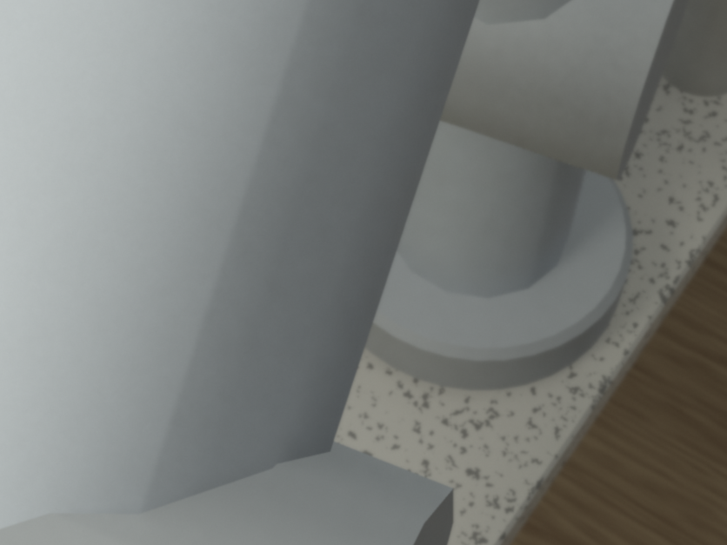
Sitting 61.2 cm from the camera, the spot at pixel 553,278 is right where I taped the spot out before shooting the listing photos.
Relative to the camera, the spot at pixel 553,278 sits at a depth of 61.2 cm.
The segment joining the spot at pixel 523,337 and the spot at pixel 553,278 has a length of 3.4 cm.
